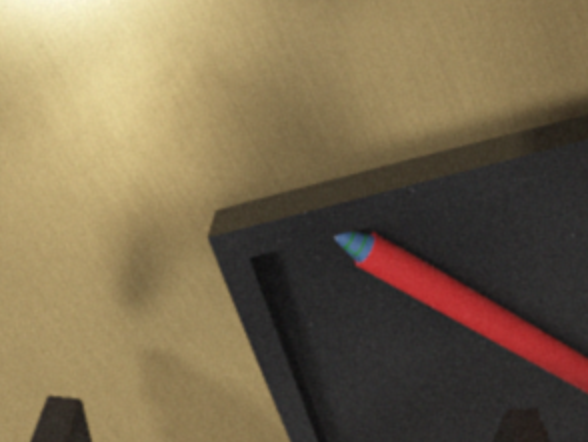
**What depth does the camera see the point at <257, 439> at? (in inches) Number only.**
6.7

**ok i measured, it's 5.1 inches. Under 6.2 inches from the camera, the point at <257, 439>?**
yes

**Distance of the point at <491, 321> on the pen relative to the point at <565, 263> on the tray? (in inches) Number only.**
0.7

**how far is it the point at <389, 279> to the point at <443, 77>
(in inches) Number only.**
1.4

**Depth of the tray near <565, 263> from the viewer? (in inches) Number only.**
4.2

